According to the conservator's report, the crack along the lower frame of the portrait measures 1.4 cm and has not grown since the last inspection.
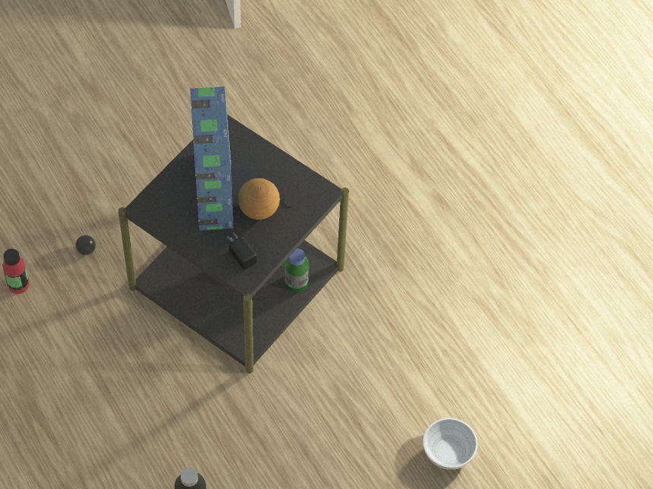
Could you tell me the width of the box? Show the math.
Depth ~ 302.9 cm
Endpoints: (194, 159), (229, 157)
Size in pixels = sqrt((229 - 194)**2 + (159 - 157)**2) = 35 px
Focal length ~ 1780 px
Actual size = depth * size in pixels / focal length = 302.9 * 35 / 1780 = 6.0 cm
